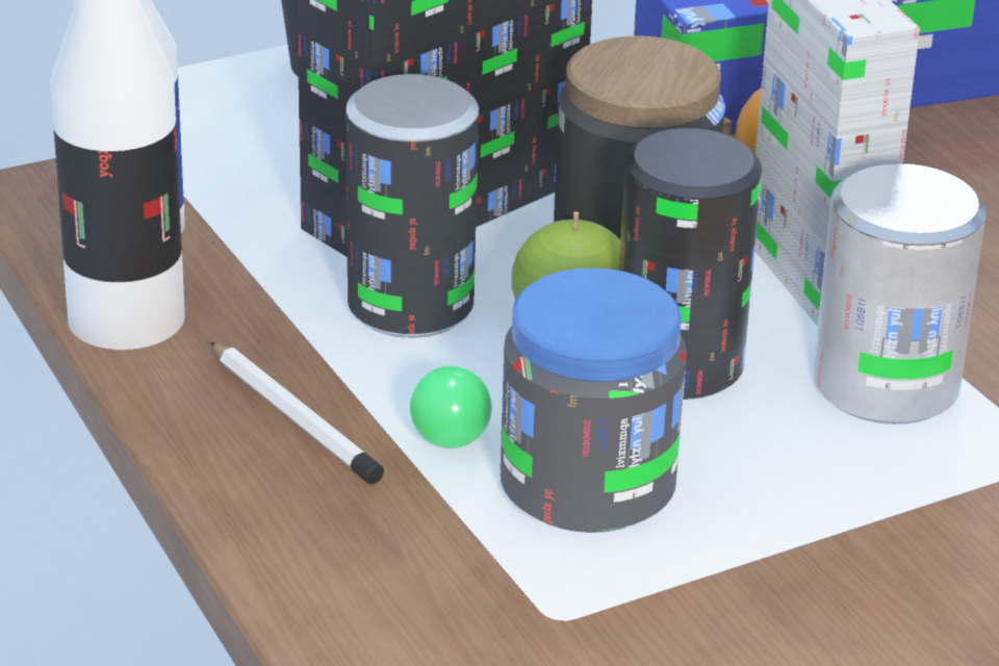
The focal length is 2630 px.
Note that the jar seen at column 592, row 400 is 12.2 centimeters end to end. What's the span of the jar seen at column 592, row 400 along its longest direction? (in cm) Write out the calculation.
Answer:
Actual span ≈ 12.2 cm (given)
Answer: 12.2 cm
